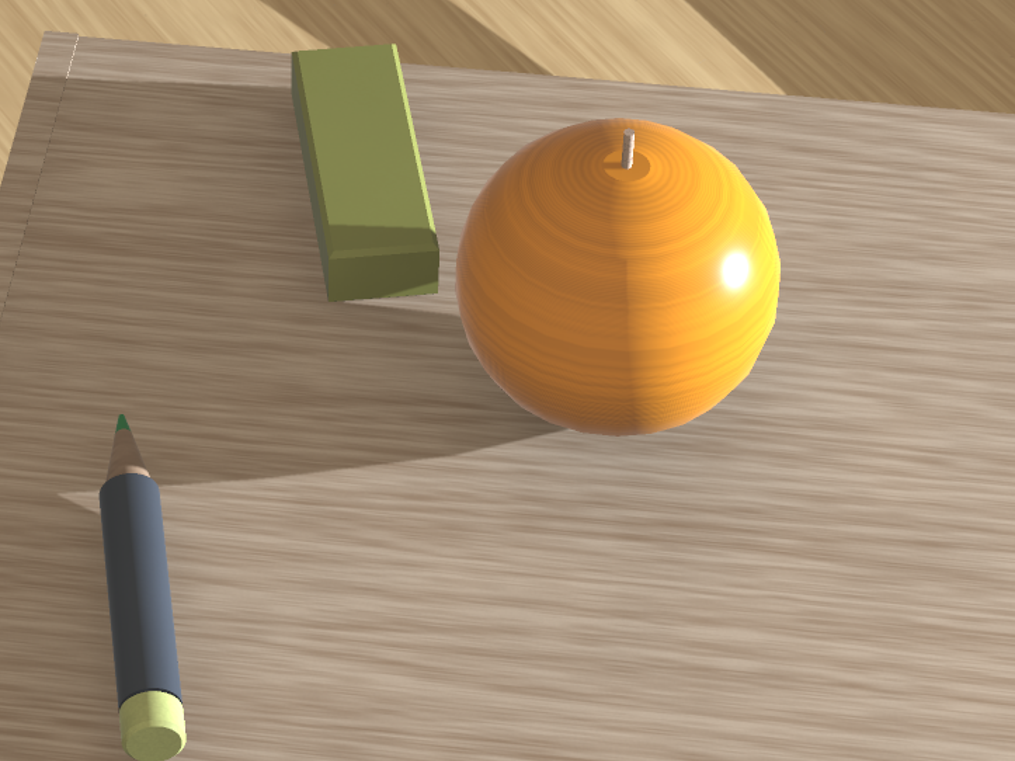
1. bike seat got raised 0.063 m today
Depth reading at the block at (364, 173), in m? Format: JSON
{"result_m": 0.94}
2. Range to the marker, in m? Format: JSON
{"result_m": 0.84}
